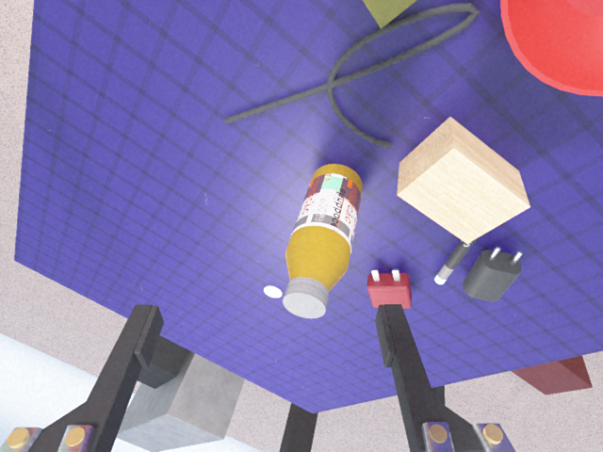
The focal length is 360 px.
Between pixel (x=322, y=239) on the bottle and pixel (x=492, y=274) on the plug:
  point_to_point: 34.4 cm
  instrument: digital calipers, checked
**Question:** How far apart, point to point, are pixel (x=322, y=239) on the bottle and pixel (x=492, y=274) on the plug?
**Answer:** 34.4 cm

